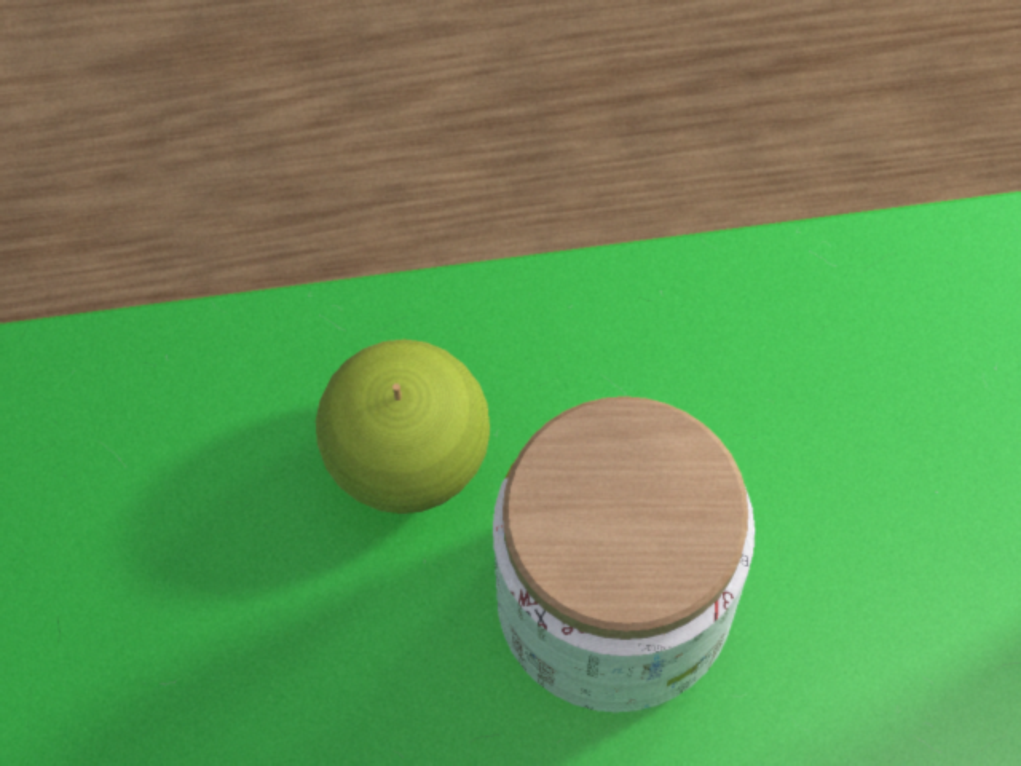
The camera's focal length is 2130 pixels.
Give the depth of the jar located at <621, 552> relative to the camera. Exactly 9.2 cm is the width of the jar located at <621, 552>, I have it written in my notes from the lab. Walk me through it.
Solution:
Actual span = 9.2 cm (your figure)
Endpoints: (495, 553), (752, 553)
Span in pixels = 752 − 495 = 257 px
Distance from the camera = focal length × actual span / span in pixels = 2130 × 9.2 / 257 = 76.2 cm
